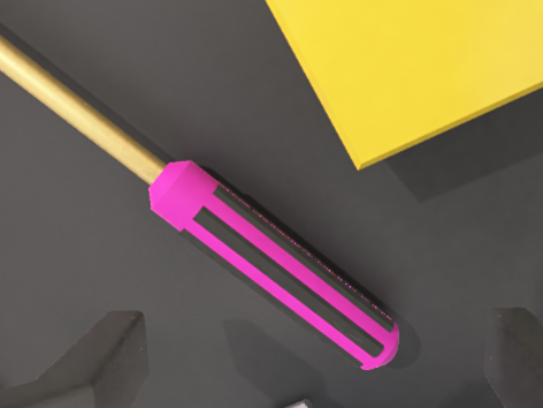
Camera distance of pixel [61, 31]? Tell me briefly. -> Roughly 10.2 centimetres.
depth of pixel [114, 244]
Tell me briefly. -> Depth: 12.3 centimetres.
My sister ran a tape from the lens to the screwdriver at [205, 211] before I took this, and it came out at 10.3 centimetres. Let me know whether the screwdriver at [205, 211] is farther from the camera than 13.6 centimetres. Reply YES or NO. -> NO
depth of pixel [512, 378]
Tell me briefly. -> The camera is 8.5 centimetres from pixel [512, 378].
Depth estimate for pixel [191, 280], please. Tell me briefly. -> The depth is 12.8 centimetres.
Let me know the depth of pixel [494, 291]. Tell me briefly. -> 11.5 centimetres.
